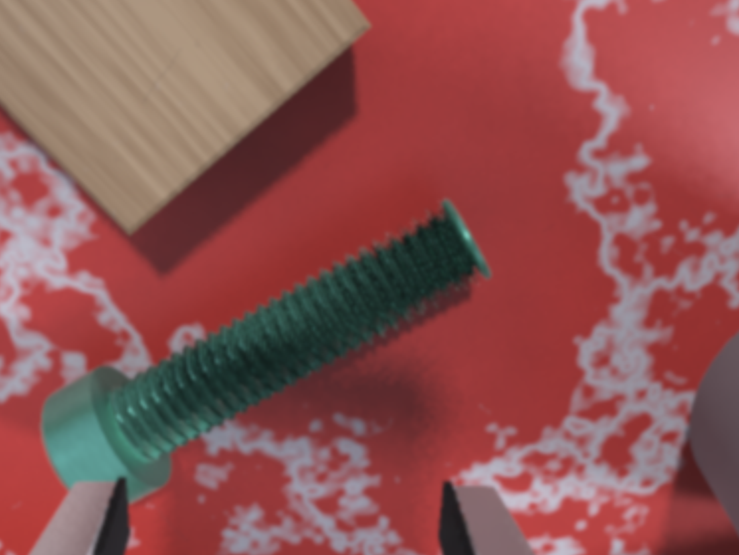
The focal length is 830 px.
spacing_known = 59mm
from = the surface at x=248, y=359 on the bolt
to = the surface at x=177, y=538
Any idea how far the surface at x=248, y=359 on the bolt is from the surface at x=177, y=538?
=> 59mm.
